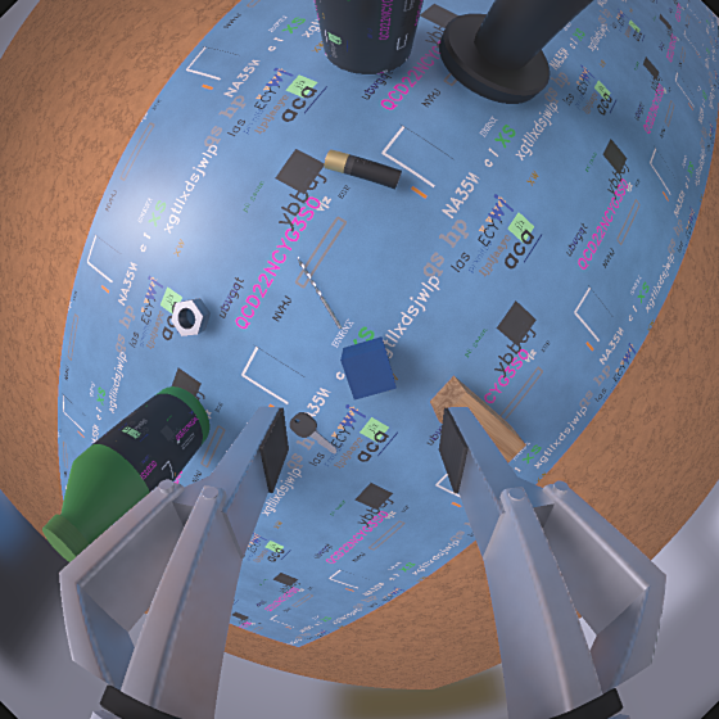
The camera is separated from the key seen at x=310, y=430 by 24.2 cm.
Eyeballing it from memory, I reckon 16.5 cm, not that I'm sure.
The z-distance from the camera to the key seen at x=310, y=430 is 24.2 cm.
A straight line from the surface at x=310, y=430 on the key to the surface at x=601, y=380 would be 27.3 cm long.
